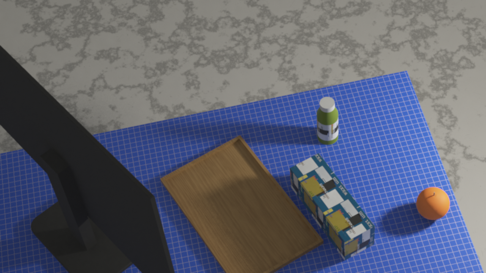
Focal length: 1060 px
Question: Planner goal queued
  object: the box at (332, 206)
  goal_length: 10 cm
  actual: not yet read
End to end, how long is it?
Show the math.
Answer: Depth ≈ 207.2 cm
Edge pixels: (300, 162), (364, 249)
Size in pixels = √((364 − 300)² + (249 − 162)²) = 108 px
Physical size = depth × size in pixels / focal length = 207.2 × 108 / 1060 = 21.1 cm
